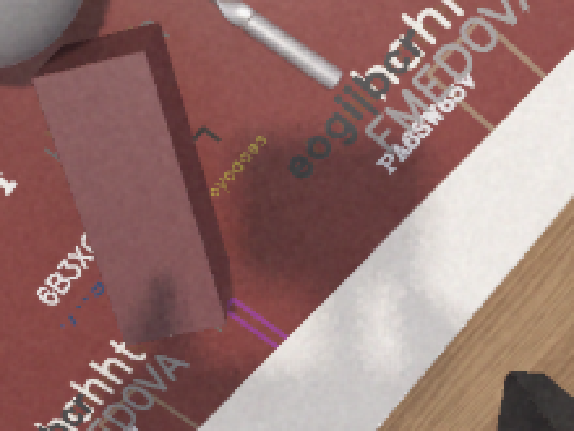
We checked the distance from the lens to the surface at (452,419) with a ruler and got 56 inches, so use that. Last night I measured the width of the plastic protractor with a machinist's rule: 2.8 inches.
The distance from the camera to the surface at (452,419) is 56 inches.
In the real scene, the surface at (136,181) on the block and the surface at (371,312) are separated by 5.3 inches, point to point.
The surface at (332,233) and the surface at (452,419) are 45.6 inches apart.
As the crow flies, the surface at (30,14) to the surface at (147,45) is 1.7 inches.
